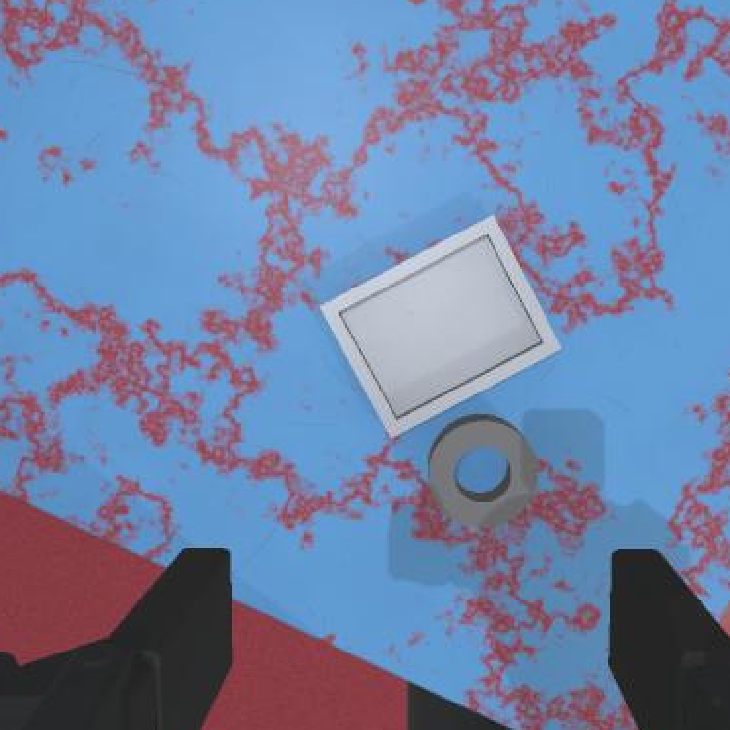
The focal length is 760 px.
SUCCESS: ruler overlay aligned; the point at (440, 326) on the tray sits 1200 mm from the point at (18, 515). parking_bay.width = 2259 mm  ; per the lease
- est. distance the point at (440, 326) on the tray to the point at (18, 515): 1200 mm
